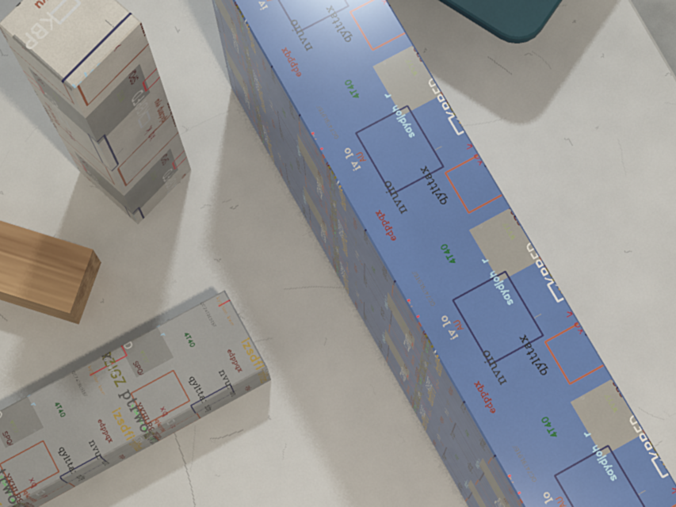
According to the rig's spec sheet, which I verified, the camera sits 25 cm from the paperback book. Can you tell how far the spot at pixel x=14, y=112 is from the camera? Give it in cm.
90.4 centimetres

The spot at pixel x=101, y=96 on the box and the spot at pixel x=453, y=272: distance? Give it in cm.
16.5 centimetres

